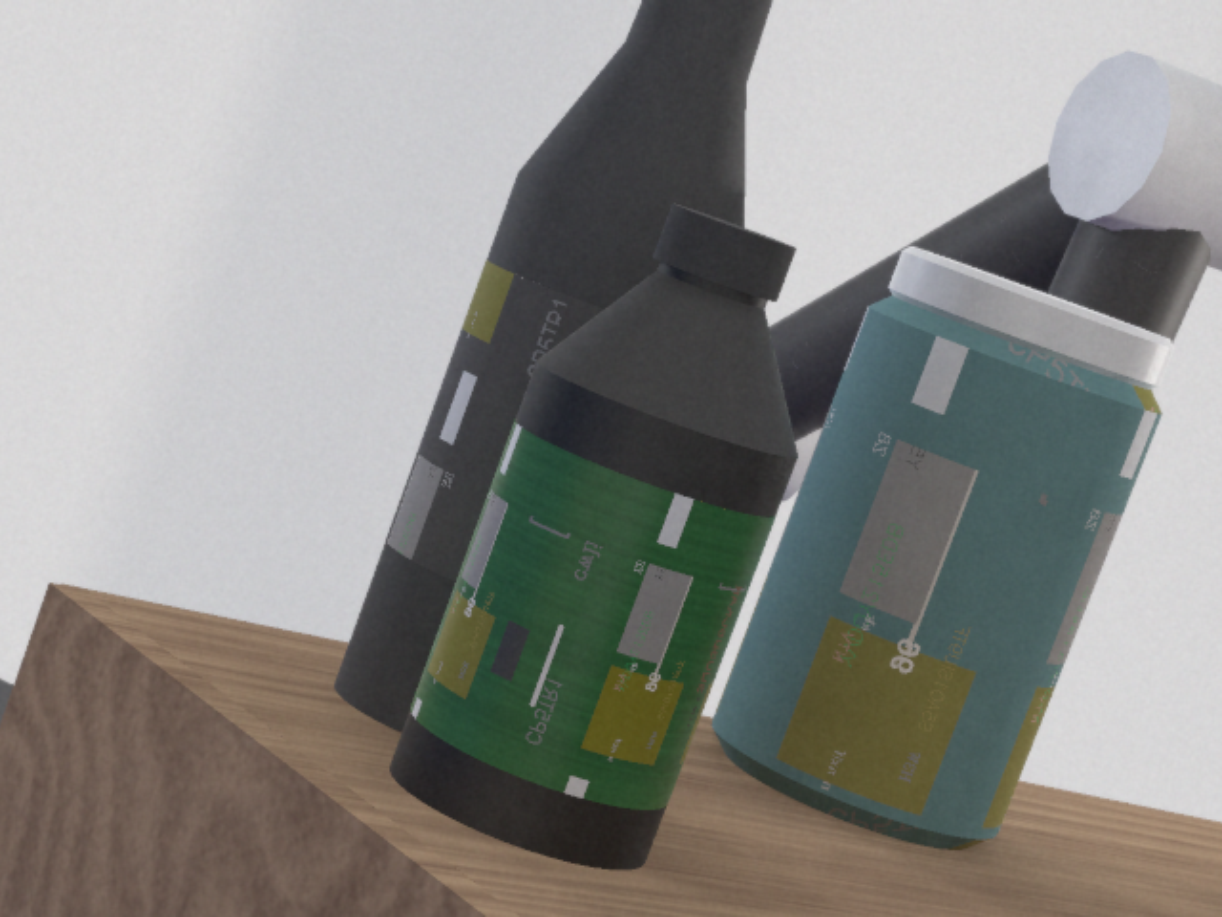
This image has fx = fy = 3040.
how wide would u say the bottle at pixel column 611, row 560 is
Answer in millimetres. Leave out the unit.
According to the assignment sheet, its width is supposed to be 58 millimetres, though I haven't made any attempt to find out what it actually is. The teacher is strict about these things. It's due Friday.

63

